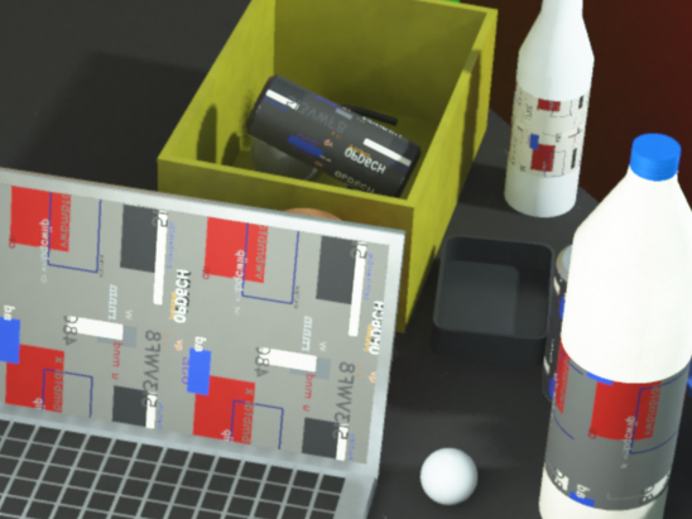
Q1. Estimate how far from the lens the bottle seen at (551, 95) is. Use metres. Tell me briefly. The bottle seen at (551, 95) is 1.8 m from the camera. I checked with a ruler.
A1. From what you told me, 1.8 m.

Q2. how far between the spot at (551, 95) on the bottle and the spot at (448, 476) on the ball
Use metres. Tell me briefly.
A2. 0.38 m

